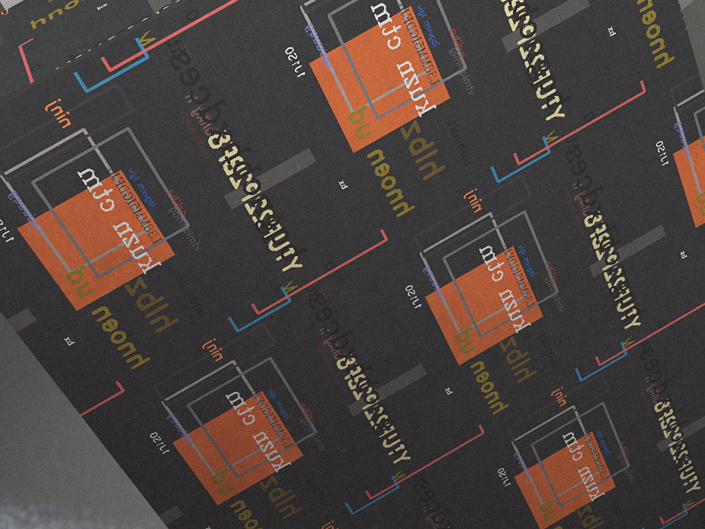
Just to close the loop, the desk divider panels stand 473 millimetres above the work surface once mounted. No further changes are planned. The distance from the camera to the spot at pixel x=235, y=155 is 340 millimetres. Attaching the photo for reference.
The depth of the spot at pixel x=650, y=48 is 366 millimetres.
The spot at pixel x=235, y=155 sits 340 millimetres from the camera.
